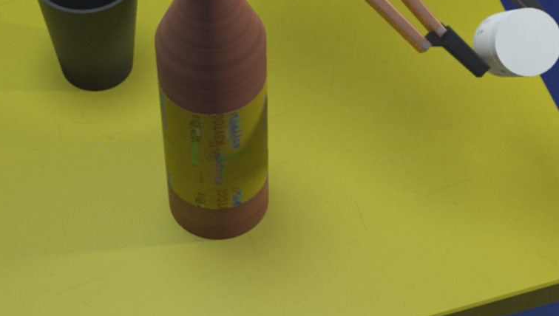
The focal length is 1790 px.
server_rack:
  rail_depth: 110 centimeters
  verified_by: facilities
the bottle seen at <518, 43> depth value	121.1 centimeters
